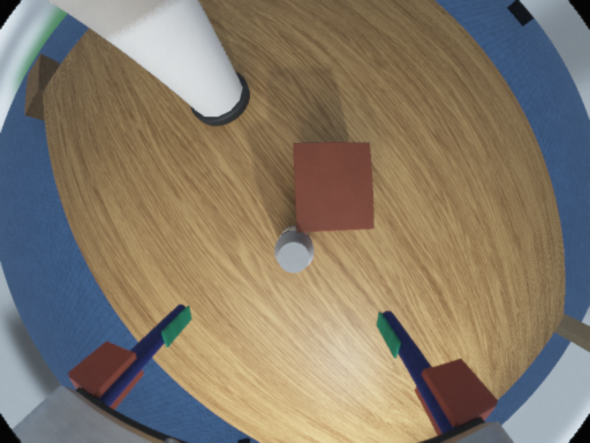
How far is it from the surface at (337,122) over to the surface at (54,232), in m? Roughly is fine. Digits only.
2.11
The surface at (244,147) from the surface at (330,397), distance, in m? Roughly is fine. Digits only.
0.46
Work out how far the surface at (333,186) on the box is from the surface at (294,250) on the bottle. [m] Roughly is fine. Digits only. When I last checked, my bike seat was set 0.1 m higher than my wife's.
0.07
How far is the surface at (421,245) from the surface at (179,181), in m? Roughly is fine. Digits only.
0.38
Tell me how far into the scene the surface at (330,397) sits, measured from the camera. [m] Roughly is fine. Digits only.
0.32
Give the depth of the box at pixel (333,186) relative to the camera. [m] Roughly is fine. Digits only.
0.21
